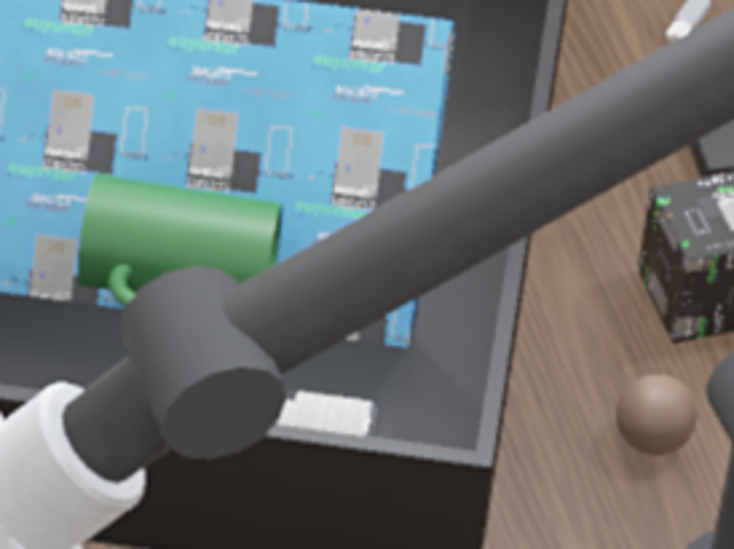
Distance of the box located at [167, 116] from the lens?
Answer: 1.85 m
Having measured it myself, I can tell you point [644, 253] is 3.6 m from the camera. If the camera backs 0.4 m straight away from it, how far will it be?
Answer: 4 m
